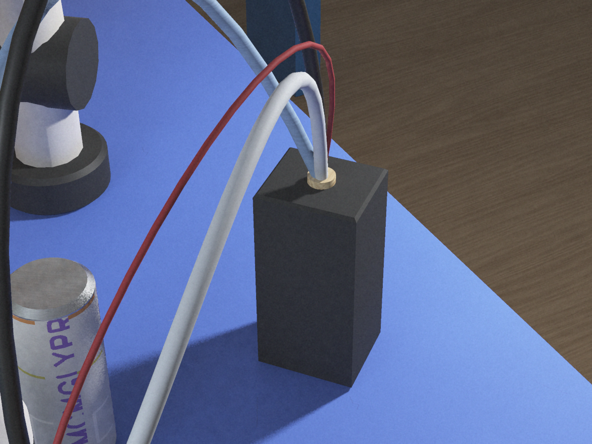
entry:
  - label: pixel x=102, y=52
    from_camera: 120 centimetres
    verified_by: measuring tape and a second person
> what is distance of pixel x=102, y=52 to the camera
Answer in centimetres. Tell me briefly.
Depth: 120 centimetres.
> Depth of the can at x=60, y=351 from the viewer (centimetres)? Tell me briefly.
The camera is 71.6 centimetres from the can at x=60, y=351.
